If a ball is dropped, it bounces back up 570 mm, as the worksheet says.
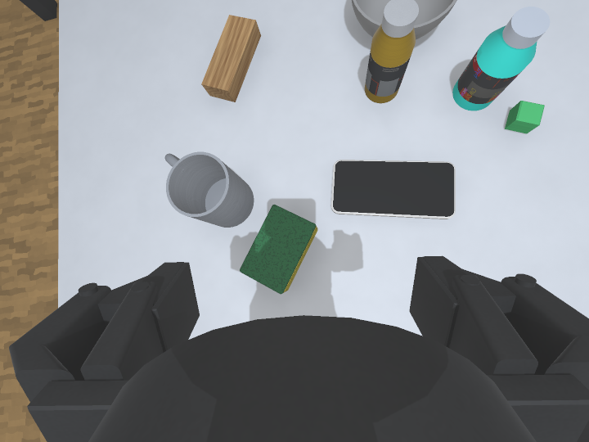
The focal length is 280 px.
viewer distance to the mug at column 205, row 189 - 364 mm
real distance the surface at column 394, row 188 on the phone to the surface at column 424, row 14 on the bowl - 234 mm
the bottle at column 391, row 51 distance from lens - 274 mm
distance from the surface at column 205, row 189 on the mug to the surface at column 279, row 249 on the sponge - 133 mm
